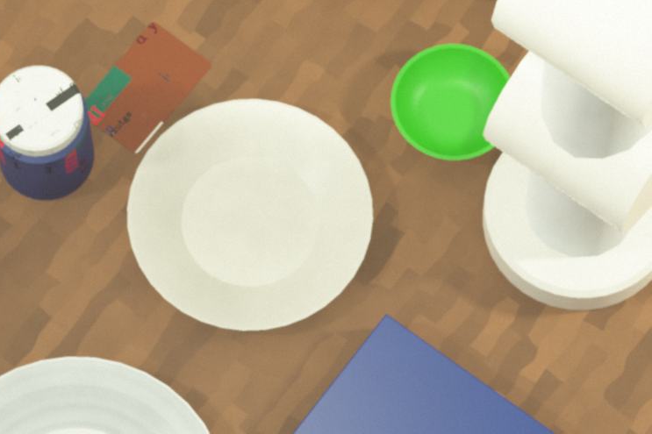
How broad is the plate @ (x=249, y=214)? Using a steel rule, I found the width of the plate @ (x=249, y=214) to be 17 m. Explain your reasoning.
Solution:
17 m can't be right, so I'll go by the picture.
Distance: about 251.5 cm
Edge pixels: (127, 214), (372, 214)
Size in pixels = 372 - 127 = 245 px
Focal length: about 3680 px
True size = distance * size in pixels / focal length = 251.5 * 245 / 3680 = 16.7 cm
